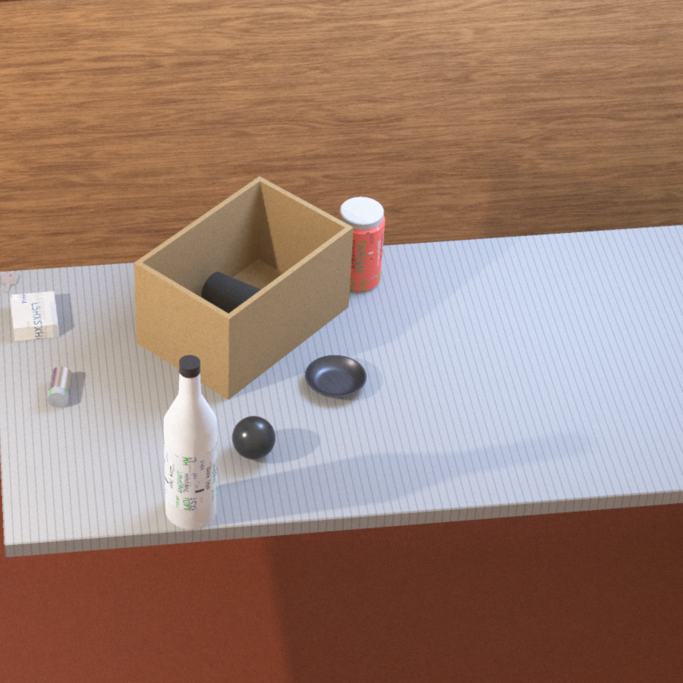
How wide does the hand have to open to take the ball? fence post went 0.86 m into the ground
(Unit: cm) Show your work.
Distance from the camera ≈ 317.6 cm
Opposite edges: (232, 437), (275, 437)
Apparent span = 275 - 232 = 43 px
Focal length ≈ 2100 px
Physical span = distance from the camera × apparent span / focal length = 317.6 × 43 / 2100 = 6.5 cm
